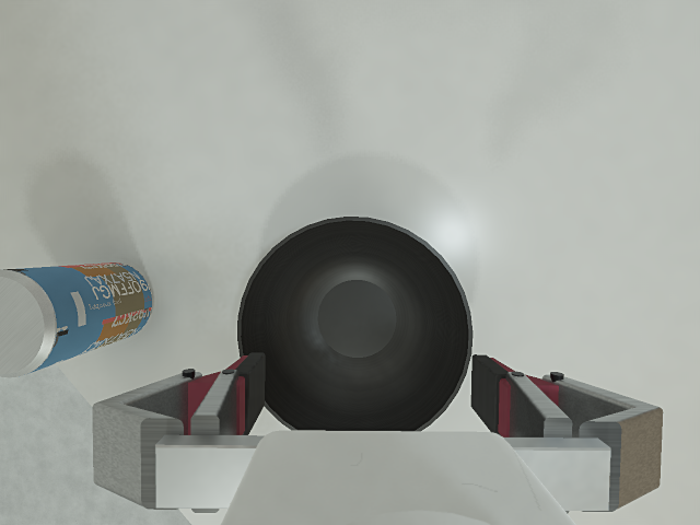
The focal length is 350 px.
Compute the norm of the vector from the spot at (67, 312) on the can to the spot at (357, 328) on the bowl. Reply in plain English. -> I get 21.9 cm.
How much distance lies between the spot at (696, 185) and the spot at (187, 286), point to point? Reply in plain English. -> About 45.7 cm, straight-line.
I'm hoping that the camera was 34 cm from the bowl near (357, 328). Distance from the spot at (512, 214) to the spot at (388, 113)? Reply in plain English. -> About 14.2 cm apart.
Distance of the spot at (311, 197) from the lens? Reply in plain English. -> About 32.5 cm from the camera.
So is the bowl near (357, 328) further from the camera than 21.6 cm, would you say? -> yes
